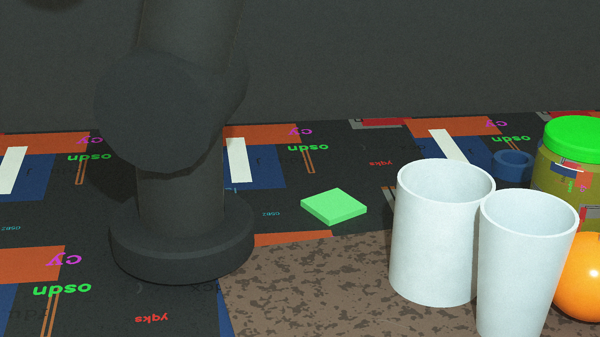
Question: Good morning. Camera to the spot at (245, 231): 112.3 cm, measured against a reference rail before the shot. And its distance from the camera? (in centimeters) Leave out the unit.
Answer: 112.3

